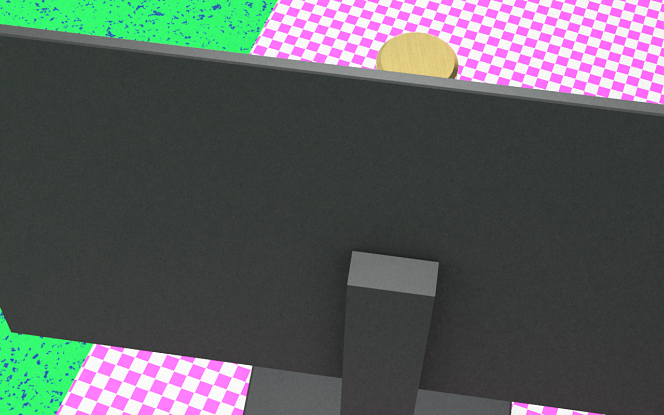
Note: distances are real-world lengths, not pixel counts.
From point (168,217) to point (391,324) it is 161 millimeters.
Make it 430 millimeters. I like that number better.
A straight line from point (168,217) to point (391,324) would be 161 millimeters long.
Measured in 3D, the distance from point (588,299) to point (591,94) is 465 millimeters.
